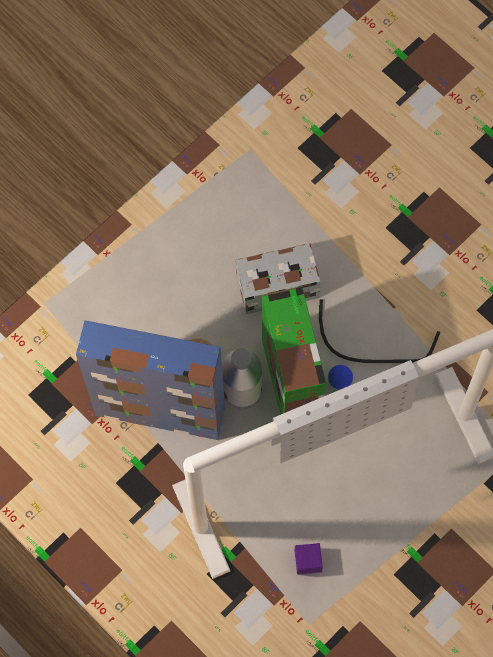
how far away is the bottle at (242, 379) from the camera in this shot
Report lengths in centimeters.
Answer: 265
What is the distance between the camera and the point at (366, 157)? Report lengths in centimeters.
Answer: 292
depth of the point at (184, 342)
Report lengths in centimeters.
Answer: 248
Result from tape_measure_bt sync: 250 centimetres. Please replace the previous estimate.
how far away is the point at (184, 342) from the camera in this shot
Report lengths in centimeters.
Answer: 250
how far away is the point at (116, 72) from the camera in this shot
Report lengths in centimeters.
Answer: 396
